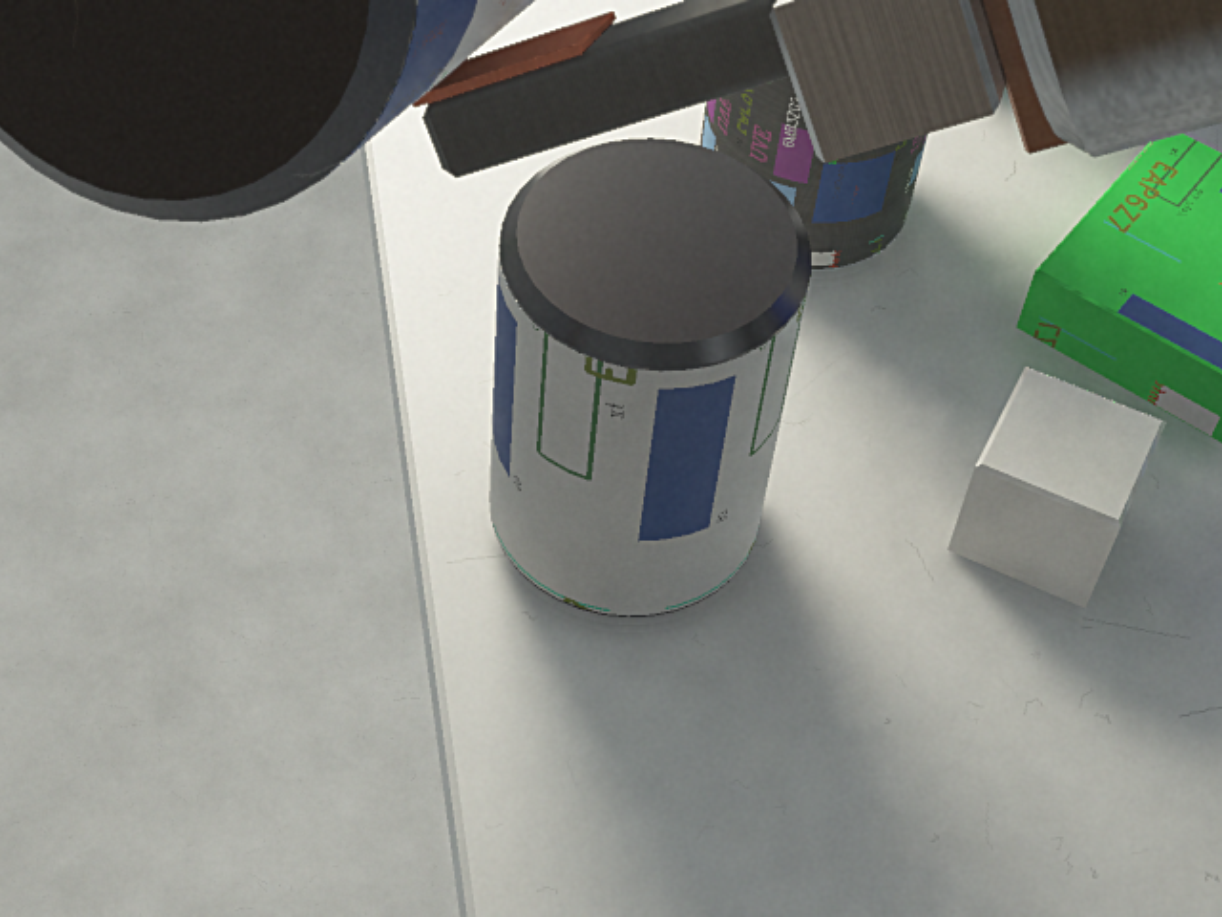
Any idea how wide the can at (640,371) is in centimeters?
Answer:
7.1 centimetres
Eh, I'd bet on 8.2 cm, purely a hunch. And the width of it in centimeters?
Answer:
7.1 centimetres
